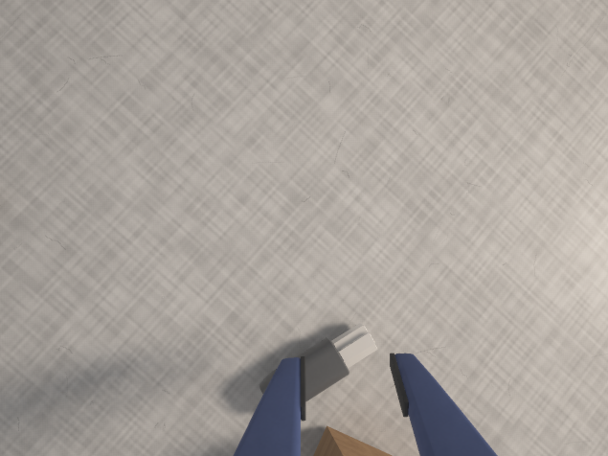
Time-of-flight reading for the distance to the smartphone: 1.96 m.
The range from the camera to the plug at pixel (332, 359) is 0.2 m.
